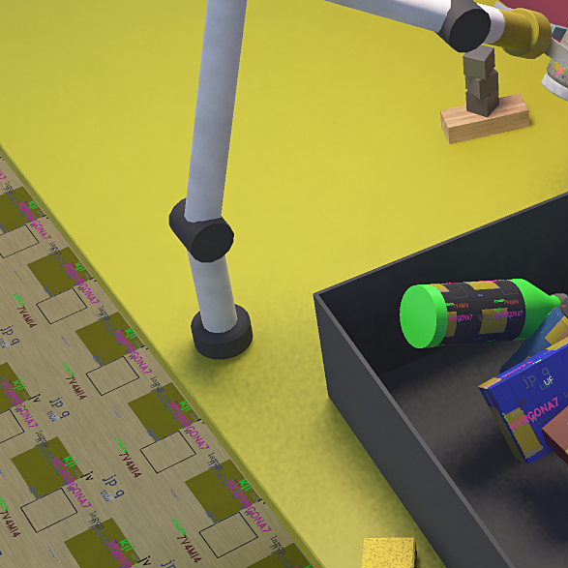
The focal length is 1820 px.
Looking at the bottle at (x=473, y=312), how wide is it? 0.07 m
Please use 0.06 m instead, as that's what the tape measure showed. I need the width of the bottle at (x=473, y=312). 0.06 m
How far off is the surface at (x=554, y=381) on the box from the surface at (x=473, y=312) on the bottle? 0.11 m
